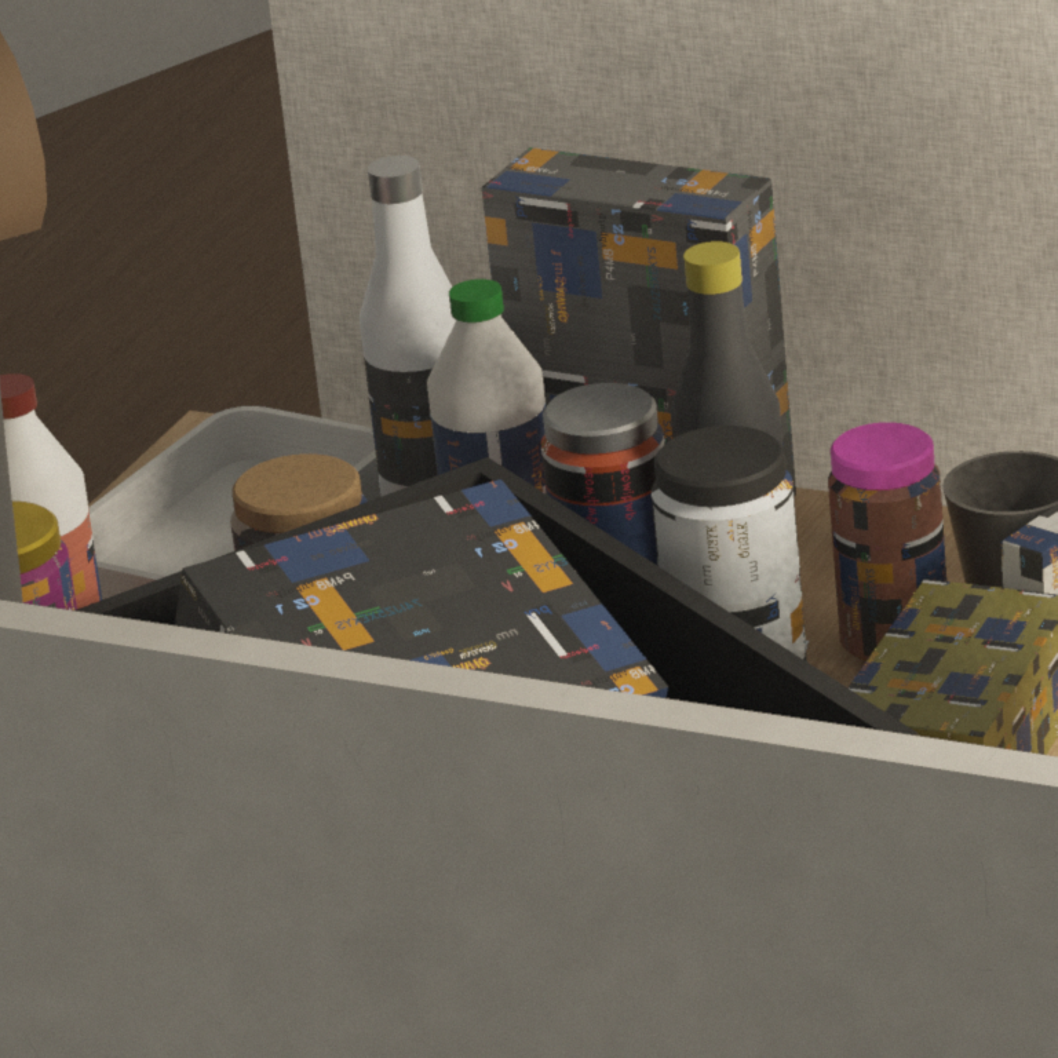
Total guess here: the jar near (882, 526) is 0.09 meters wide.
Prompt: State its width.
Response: 0.06 meters

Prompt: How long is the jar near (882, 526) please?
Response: 0.11 meters

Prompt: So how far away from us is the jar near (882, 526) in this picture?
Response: 2.72 meters

